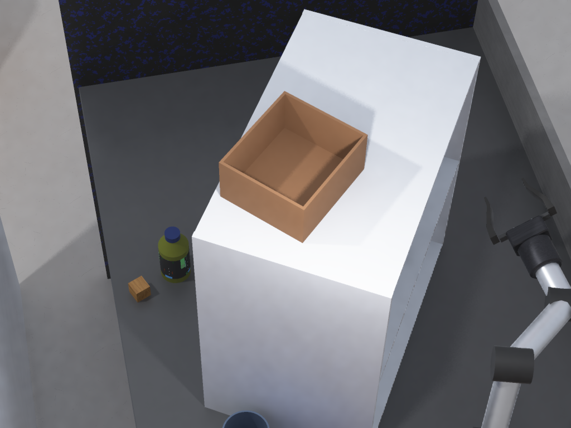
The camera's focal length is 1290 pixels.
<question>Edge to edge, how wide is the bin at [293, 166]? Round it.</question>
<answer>18 cm</answer>
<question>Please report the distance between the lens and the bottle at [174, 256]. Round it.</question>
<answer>248 cm</answer>
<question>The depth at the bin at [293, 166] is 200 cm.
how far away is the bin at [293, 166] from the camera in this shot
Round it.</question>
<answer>200 cm</answer>
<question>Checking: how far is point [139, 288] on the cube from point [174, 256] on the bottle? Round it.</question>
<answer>10 cm</answer>
